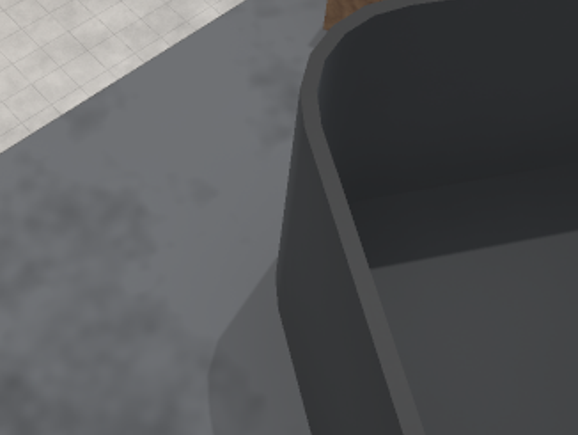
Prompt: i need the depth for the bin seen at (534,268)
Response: 223 mm

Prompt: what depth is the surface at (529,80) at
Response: 200 mm

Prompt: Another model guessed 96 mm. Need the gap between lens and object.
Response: 200 mm

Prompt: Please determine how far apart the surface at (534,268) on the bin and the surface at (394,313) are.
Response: 40 mm

